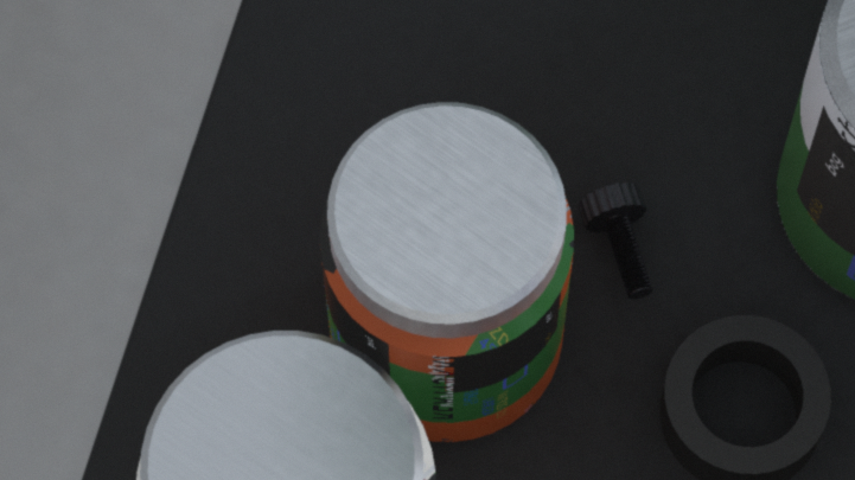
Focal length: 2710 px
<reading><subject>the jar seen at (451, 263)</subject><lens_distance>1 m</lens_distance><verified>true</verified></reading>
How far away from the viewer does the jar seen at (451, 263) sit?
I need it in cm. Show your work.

Depth: about 100.0 cm (from the question)
So the depth is 100.0 cm.
